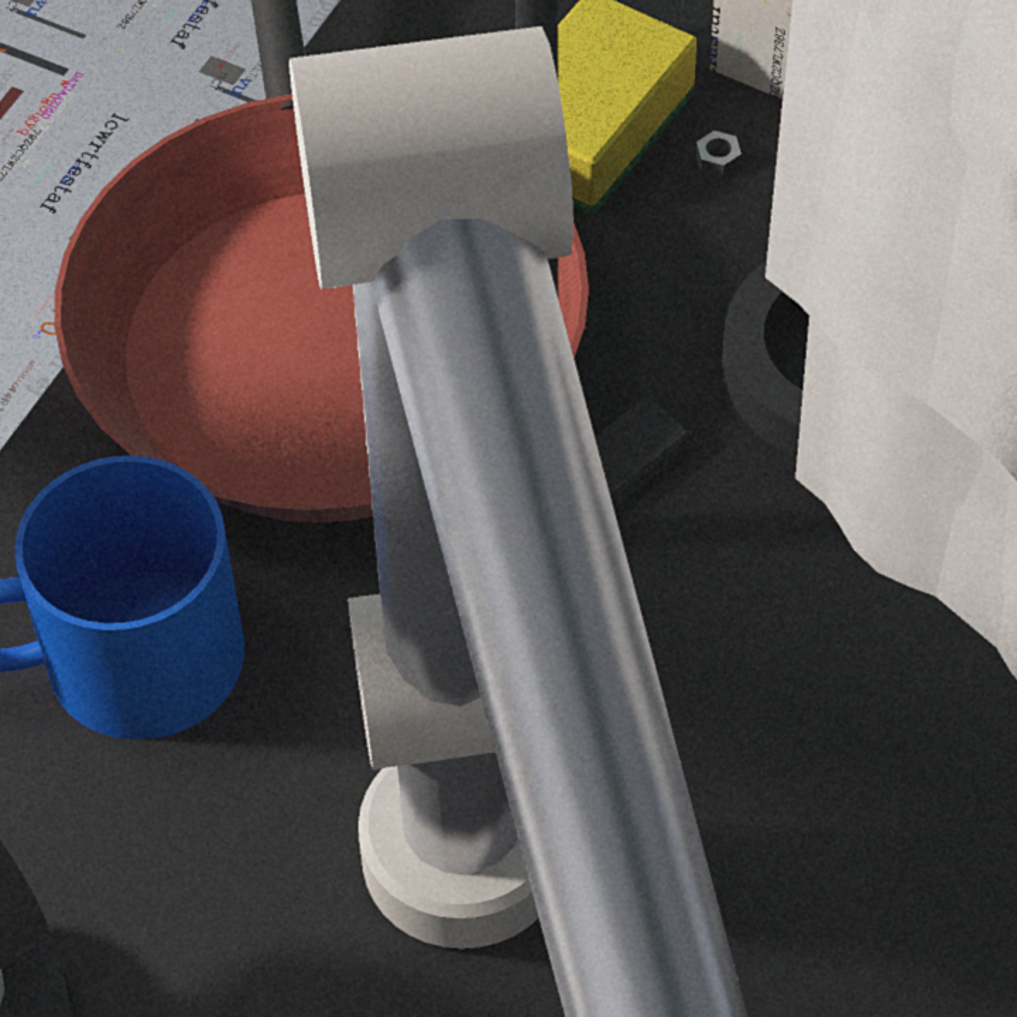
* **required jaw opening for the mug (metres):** 0.11
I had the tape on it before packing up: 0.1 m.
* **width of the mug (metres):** 0.1
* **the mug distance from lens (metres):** 1.14
